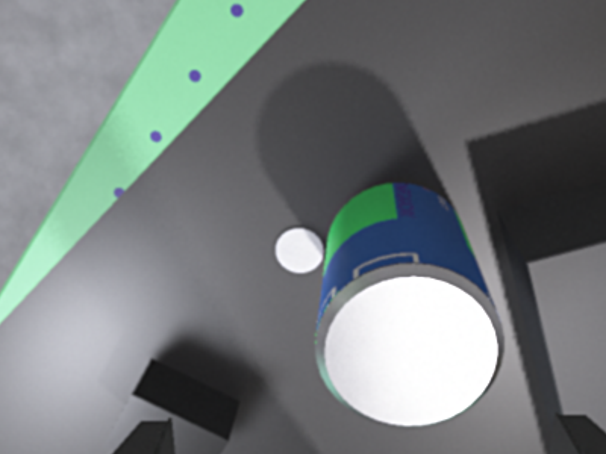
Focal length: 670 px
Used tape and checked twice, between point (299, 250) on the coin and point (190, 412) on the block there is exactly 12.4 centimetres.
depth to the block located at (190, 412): 42.4 centimetres
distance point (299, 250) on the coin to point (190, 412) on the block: 12.4 centimetres
